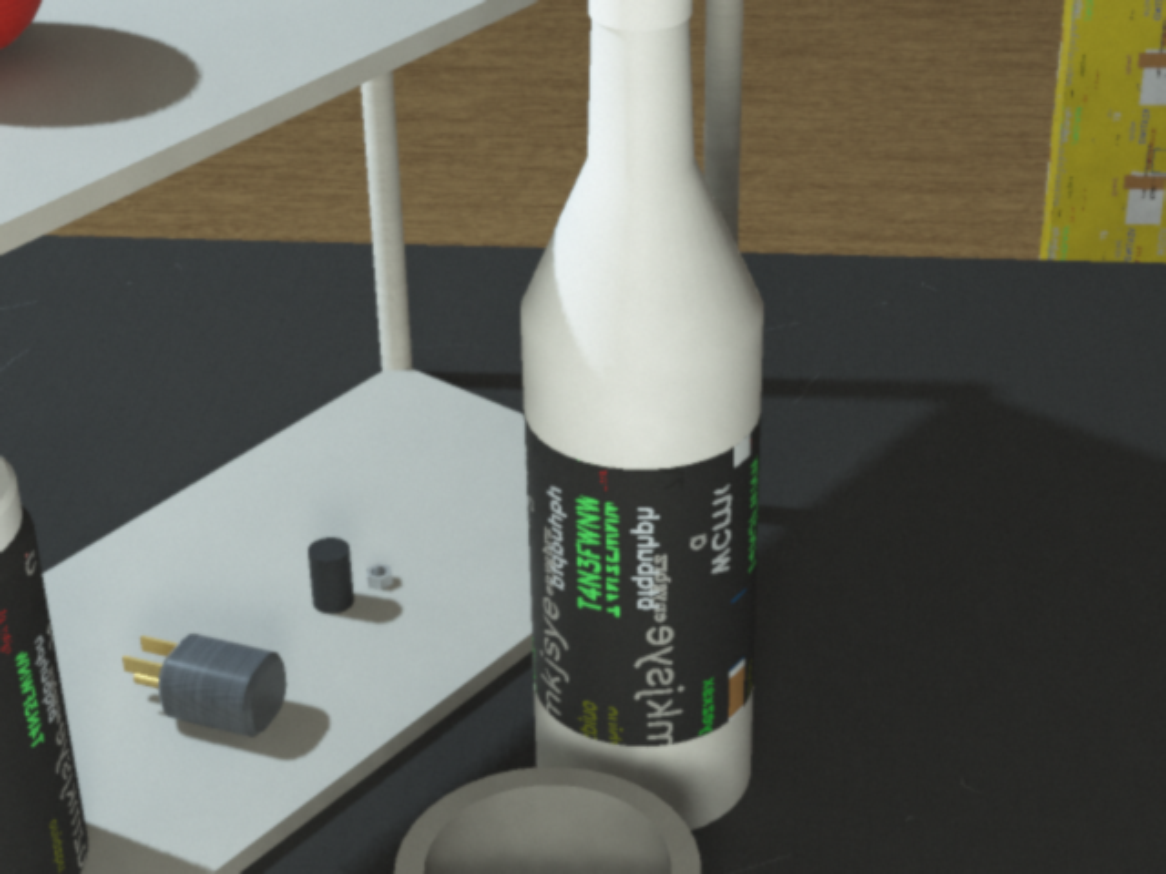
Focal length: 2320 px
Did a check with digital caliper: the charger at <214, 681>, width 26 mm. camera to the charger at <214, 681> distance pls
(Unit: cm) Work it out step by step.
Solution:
Physical size ≈ 2.6 cm (given)
Edge pixels: (193, 722), (212, 638)
Size in the image = √((212 - 193)² + (722 - 638)²) = 86 px
Distance from the camera = focal length · physical size / size in the image = 2320 · 2.6 / 86 = 70.1 cm
